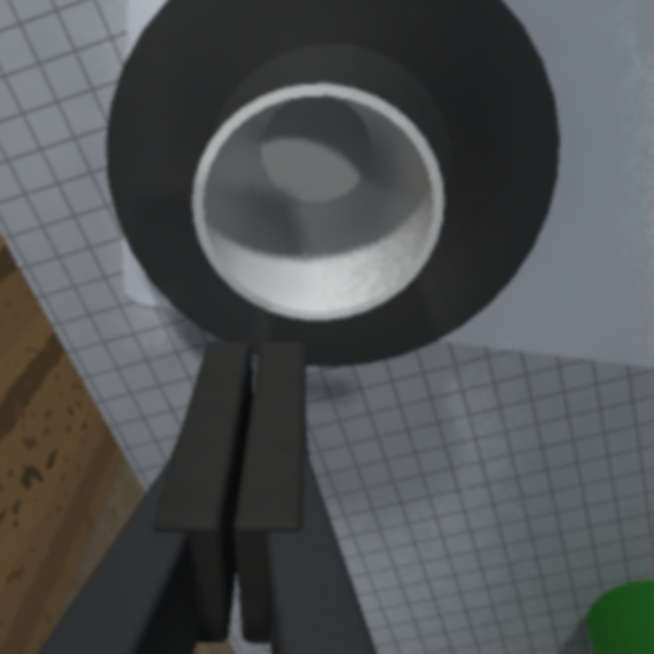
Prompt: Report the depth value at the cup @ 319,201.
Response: 23.8 centimetres

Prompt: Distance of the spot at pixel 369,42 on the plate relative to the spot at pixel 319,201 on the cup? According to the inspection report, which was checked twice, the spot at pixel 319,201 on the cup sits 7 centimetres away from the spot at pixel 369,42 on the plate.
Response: 7 centimetres

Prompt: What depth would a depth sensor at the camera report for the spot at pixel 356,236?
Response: 21 centimetres

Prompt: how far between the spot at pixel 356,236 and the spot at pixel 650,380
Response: 19.3 centimetres

